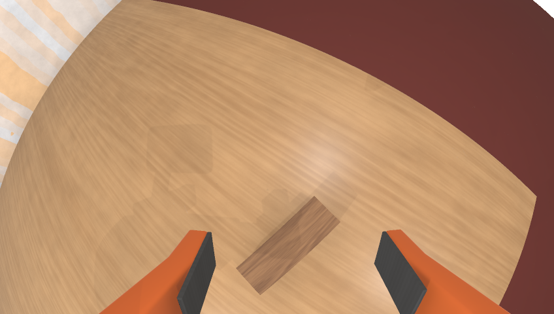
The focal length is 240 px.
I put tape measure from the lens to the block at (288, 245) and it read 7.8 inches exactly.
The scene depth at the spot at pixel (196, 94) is 11.8 inches.
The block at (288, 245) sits 7.8 inches from the camera.
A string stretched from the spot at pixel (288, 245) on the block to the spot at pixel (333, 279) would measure 2.5 inches.
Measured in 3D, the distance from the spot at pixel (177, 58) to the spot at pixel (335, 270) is 14.4 inches.
